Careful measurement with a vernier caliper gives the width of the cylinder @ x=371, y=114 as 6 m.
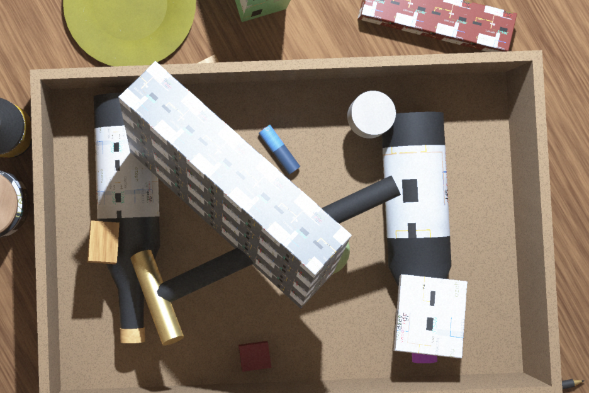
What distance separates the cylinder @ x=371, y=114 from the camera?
Somewhere near 141cm.
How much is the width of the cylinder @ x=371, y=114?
That 6 m doesn't fit this picture. I'd estimate 6cm.
